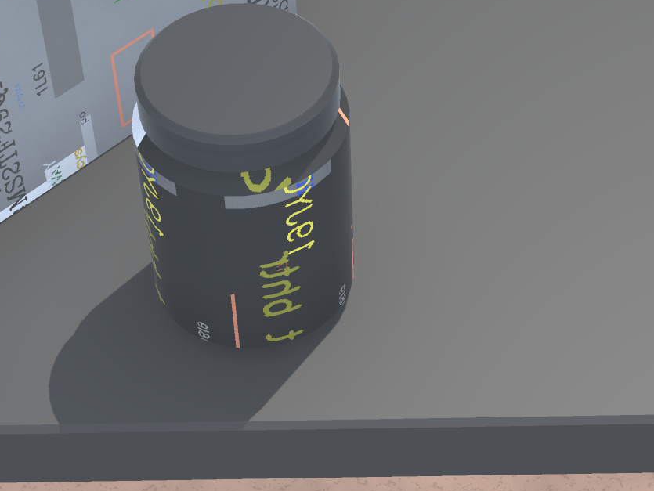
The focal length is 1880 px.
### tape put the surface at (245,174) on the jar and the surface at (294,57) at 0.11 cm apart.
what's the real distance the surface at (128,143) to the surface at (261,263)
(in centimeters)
11.8 cm

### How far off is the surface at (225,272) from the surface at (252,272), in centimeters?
0.8 cm

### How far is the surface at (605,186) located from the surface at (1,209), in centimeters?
20.3 cm

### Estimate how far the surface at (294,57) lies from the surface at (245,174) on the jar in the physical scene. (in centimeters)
Roughly 3.8 cm. The 0.11 cm figure must have the wrong number or unit.

